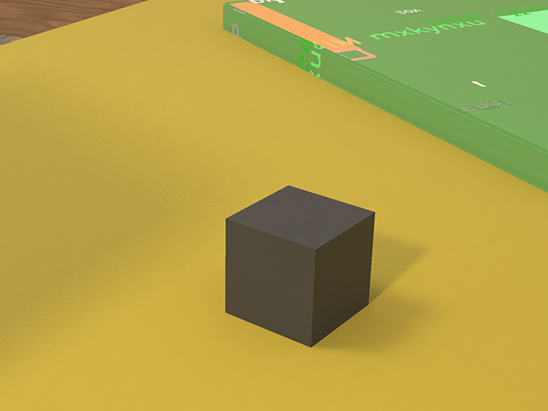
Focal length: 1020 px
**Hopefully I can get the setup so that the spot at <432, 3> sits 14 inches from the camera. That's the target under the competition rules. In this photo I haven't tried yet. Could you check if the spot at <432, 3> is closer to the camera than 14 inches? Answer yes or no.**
no

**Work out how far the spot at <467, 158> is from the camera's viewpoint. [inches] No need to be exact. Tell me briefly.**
12 inches from the camera.

